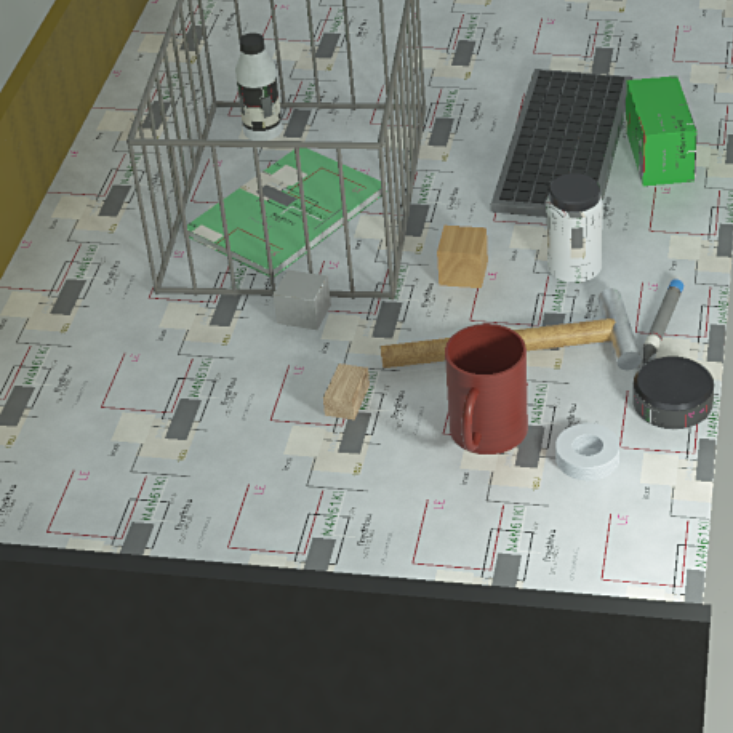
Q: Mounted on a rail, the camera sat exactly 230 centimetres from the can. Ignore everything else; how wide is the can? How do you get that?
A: Depth = 230.0 cm, as given
Opposite edges: (634, 392), (712, 392)
Size in pixels = 712 - 634 = 78 px
Focal length: about 1960 px
True size = depth * size in pixels / focal length = 230.0 * 78 / 1960 = 9.2 cm
